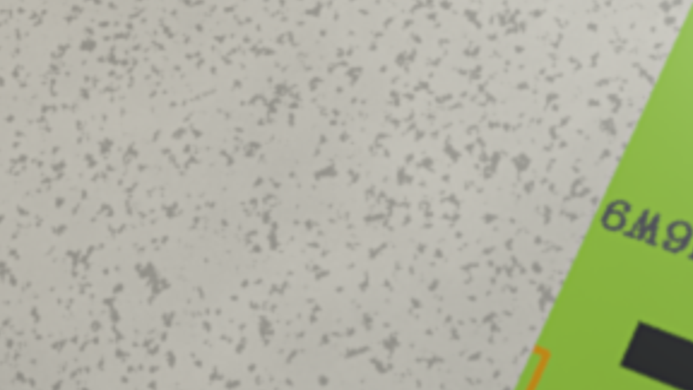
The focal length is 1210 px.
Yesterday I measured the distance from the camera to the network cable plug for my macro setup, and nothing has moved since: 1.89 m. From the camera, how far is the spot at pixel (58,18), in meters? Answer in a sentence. Relative to the camera, the spot at pixel (58,18) sits at a depth of 0.299 m.
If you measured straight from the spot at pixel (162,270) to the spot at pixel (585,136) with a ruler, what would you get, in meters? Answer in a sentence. The spot at pixel (162,270) and the spot at pixel (585,136) are 0.094 m apart.
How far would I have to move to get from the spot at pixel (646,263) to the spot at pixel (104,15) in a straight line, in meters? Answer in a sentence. The vector from the spot at pixel (646,263) to the spot at pixel (104,15) has a length of 0.151 m.
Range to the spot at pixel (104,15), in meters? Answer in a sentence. Seen from the camera, the spot at pixel (104,15) lies at a depth of 0.295 m.
